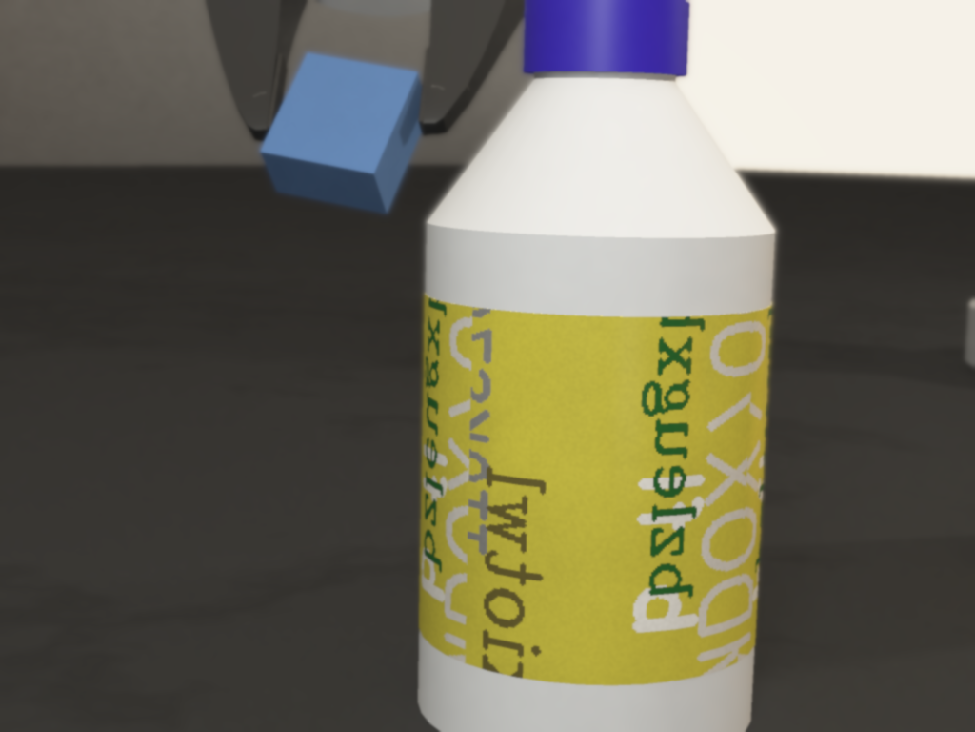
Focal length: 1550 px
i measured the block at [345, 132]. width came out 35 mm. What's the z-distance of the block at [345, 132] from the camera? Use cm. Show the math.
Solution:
Real span ≈ 3.5 cm (given)
Endpoints: (276, 117), (415, 145)
Span in pixels = √((415 - 276)² + (145 - 117)²) = 142 px
Distance = focal length × real span / span in pixels = 1550 × 3.5 / 142 = 38.2 cm
